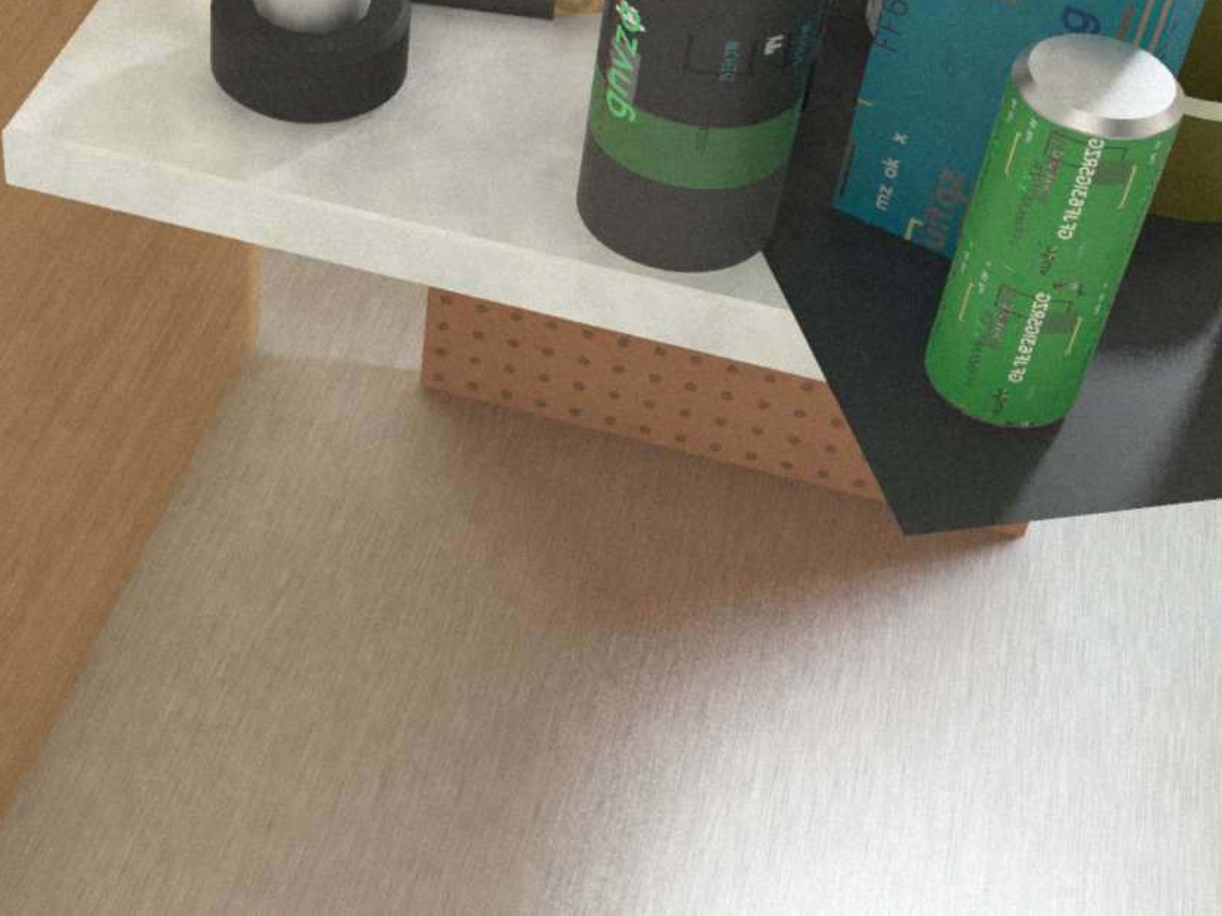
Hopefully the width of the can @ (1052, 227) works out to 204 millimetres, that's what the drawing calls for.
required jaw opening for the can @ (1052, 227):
51 millimetres
